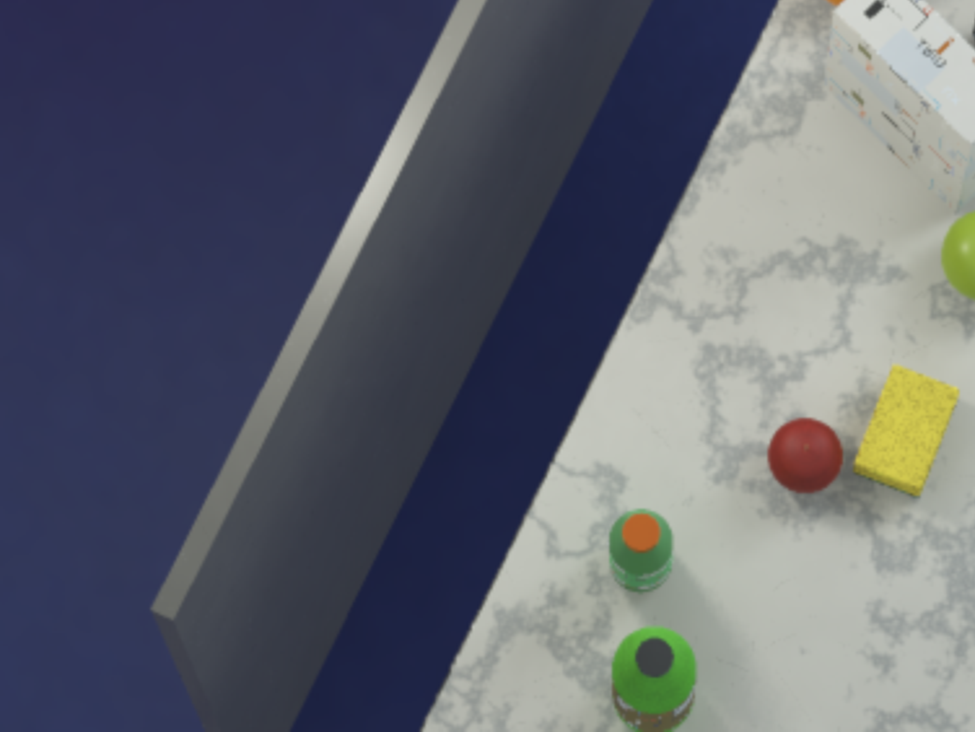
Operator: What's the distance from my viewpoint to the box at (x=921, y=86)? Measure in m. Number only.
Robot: 4.63
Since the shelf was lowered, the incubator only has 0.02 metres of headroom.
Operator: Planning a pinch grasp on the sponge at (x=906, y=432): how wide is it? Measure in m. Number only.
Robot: 0.06
